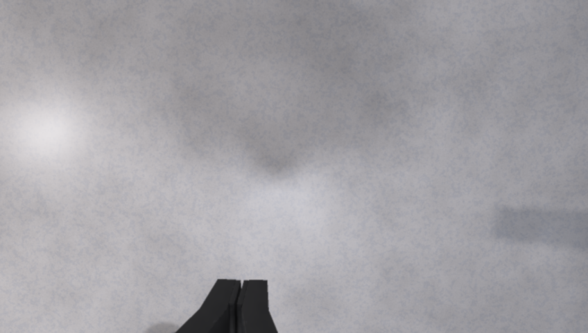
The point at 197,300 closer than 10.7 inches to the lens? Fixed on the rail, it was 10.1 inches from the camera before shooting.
yes

